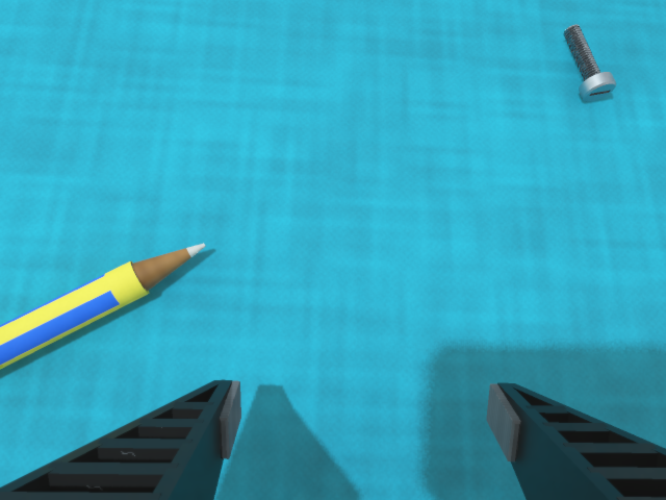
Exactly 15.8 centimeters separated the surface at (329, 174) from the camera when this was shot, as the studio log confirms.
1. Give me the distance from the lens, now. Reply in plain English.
It's 15.8 centimeters away.
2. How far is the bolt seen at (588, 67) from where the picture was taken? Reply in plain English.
That's 16.9 centimeters.
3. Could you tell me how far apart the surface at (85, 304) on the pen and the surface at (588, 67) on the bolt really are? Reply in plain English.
Straight line: 17.1 centimeters.
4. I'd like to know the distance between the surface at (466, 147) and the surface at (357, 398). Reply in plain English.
I get 8.6 centimeters.
